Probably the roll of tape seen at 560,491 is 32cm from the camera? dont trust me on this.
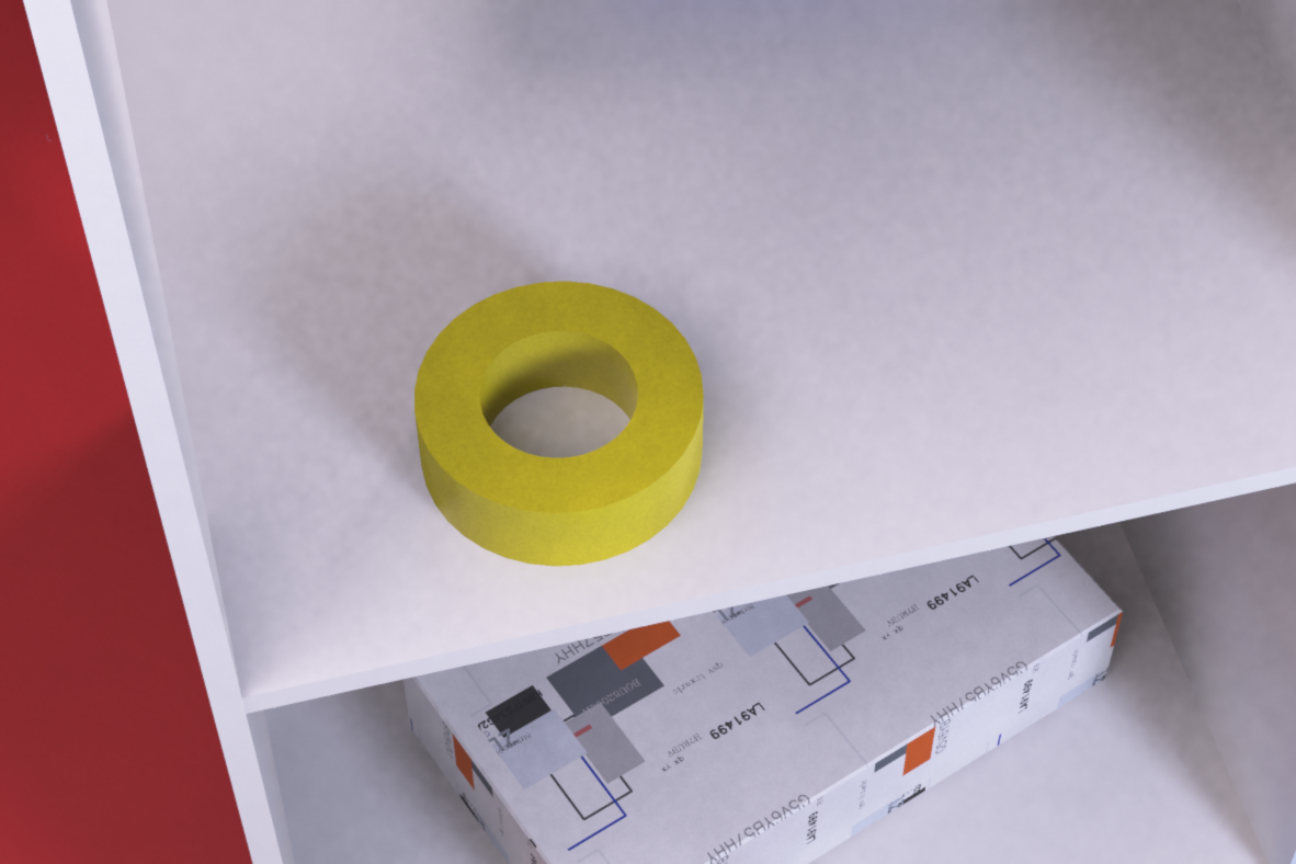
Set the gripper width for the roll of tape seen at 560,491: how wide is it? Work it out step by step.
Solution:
Depth ~ 53.9 cm
Edges: (416, 423), (702, 423)
Apparent size = 702 - 416 = 286 px
Focal length ~ 2690 px
Actual size = depth * apparent size / focal length = 53.9 * 286 / 2690 = 5.7 cm
